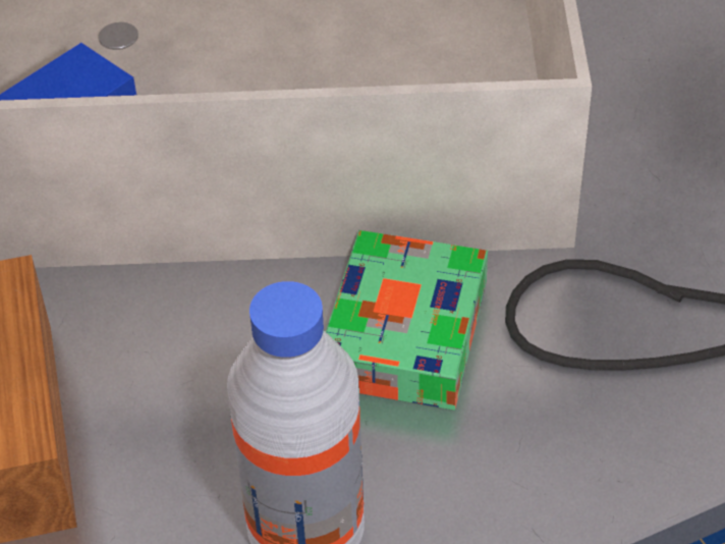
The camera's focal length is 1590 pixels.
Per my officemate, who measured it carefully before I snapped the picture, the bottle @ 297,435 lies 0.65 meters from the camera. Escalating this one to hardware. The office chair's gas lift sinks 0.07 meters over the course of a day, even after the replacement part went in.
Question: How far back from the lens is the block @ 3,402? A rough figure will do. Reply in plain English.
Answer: 0.73 meters.

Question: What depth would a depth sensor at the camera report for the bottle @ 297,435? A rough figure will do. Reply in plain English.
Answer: It's 0.65 meters.

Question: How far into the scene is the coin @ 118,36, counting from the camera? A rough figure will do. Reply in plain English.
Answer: Depth: 0.98 meters.

